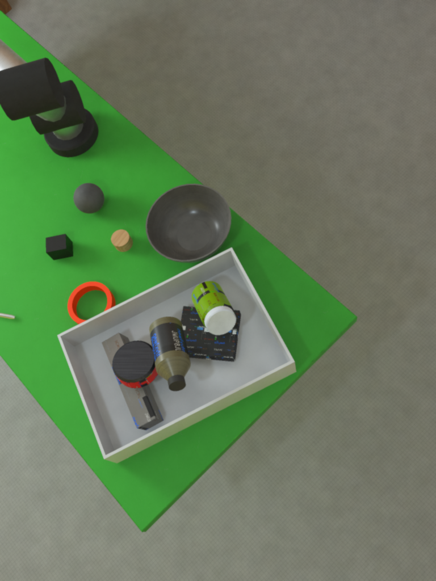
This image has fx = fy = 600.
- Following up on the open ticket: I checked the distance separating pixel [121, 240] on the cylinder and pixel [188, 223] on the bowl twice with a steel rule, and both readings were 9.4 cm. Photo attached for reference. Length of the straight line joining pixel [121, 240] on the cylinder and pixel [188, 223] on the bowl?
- 9.4 cm
